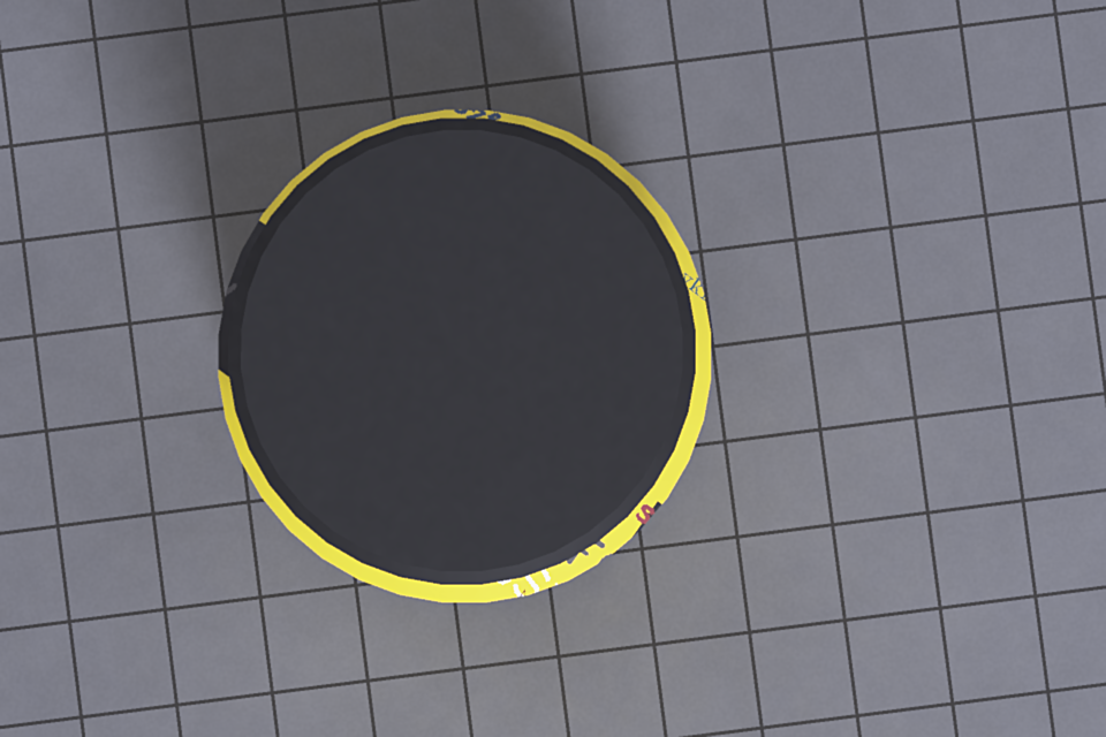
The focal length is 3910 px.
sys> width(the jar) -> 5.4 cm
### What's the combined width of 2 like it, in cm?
That comes to 10.8 cm.

